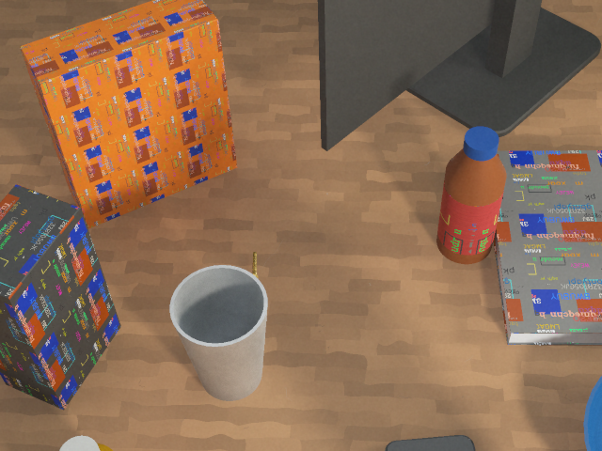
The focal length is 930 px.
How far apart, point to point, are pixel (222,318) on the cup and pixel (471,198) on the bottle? 0.248 metres
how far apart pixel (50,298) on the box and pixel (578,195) 0.524 metres
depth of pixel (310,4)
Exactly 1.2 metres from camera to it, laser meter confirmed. 1.2 metres
